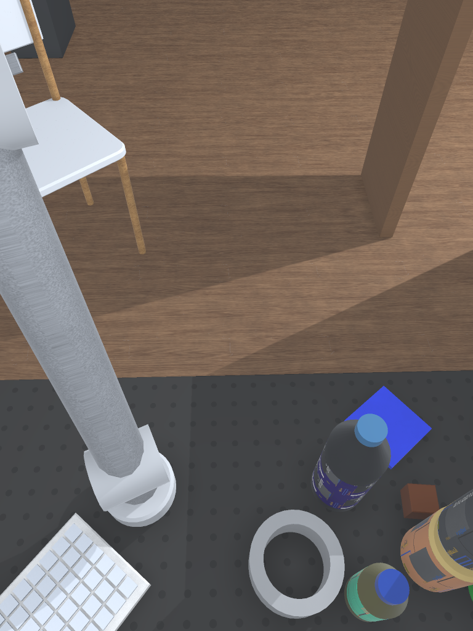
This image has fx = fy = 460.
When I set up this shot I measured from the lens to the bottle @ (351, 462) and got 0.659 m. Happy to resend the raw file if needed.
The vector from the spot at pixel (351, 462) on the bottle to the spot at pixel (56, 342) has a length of 0.435 m.
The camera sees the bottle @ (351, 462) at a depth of 0.659 m.
